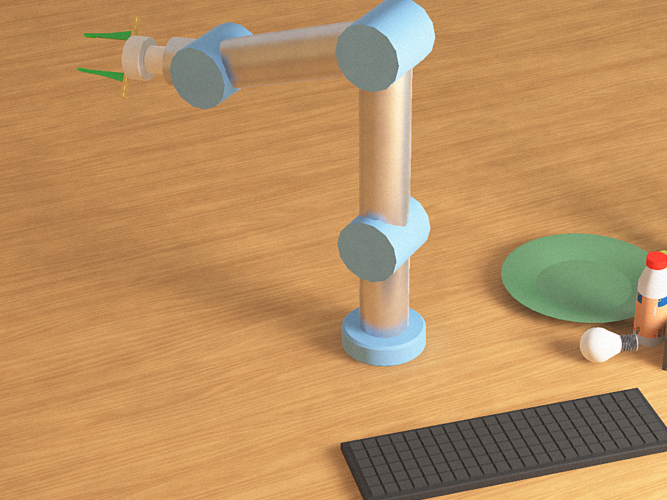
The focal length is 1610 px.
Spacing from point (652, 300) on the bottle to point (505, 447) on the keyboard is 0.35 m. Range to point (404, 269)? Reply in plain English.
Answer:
In camera coordinates, point (404, 269) has a depth of 2.28 m.
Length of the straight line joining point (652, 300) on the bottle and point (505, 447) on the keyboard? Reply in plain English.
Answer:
Straight-line distance, point (652, 300) on the bottle to point (505, 447) on the keyboard: 0.35 m.
